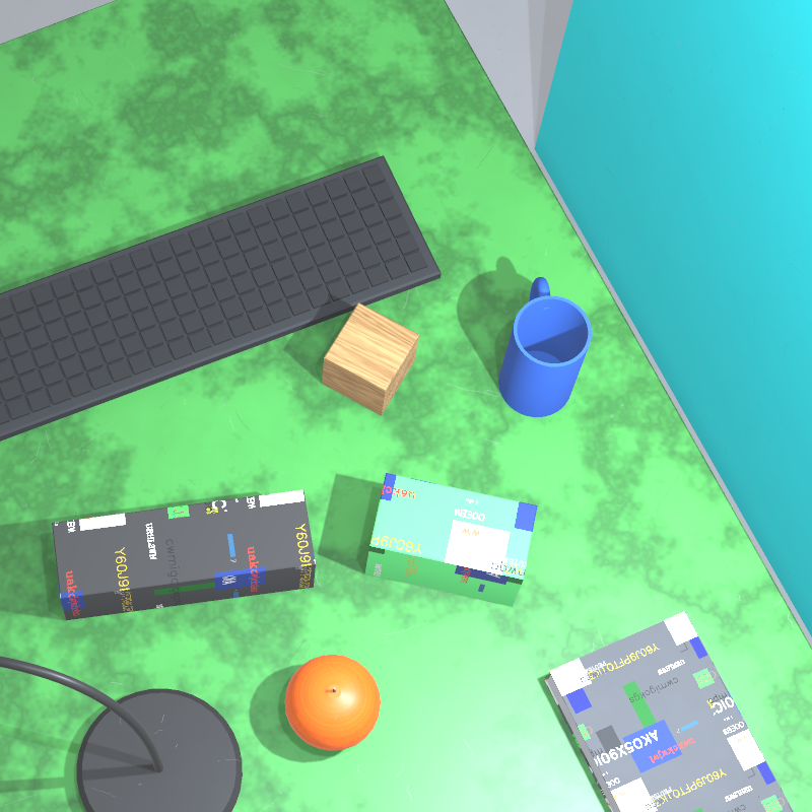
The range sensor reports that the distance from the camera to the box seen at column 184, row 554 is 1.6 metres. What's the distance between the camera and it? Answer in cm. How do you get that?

Depth = 160.0 cm (given)
Answer: 160.0 cm
